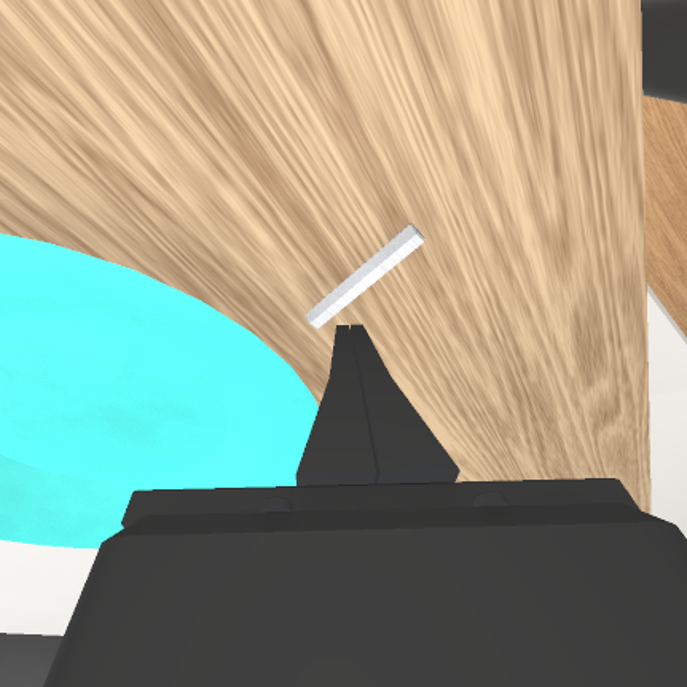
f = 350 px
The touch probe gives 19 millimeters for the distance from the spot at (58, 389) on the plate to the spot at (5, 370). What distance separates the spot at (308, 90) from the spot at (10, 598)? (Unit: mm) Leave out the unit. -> 514
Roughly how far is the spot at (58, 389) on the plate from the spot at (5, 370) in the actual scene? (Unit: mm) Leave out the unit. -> 19
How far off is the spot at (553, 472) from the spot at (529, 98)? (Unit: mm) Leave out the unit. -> 241
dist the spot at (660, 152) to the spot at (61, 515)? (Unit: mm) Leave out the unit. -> 1227
